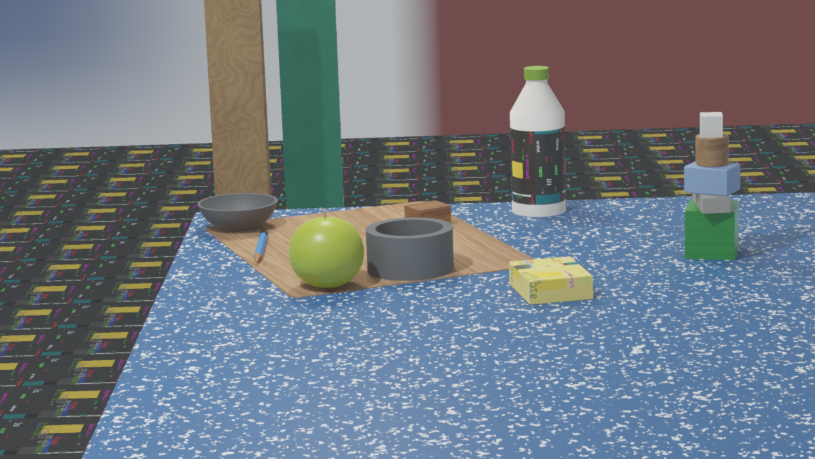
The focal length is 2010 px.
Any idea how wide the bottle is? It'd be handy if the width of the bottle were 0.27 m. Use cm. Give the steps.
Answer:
Depth ≈ 246.5 cm
Endpoints: (511, 141), (564, 140)
Size in the image = √((564 − 511)² + (141 − 140)²) = 53 px
True size = depth × size in the image / focal length = 246.5 × 53 / 2010 = 6.5 cm
